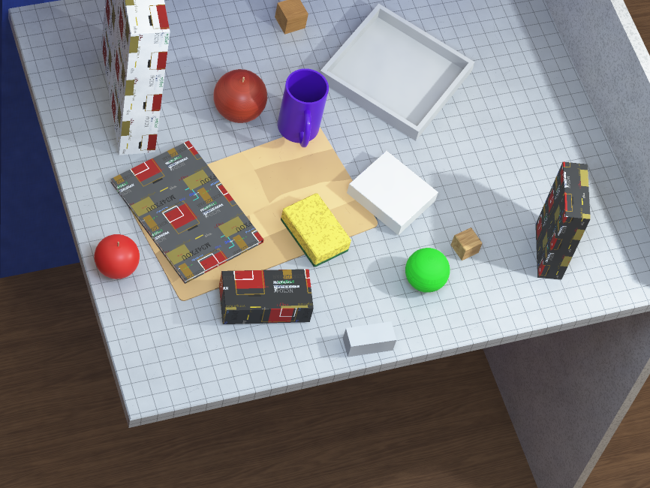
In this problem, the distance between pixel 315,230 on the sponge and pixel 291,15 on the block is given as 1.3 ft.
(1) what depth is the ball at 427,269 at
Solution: About 9.6 ft.
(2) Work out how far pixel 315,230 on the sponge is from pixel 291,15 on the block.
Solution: 1.3 ft.
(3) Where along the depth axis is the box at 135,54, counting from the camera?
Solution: About 9.3 ft.
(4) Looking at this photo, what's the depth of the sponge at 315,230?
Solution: About 9.8 ft.
